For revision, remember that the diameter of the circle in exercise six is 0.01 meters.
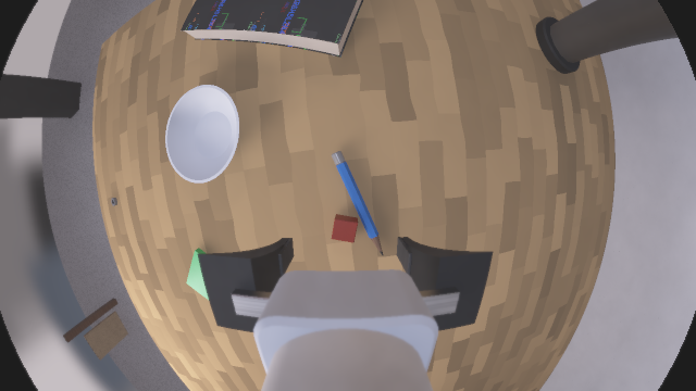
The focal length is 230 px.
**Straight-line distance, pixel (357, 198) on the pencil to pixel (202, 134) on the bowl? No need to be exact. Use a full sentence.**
The 3D distance between pixel (357, 198) on the pencil and pixel (202, 134) on the bowl comes to 0.19 meters.

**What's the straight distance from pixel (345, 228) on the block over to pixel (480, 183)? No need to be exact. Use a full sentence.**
Taking depth into account, pixel (345, 228) on the block and pixel (480, 183) are 0.16 meters apart.

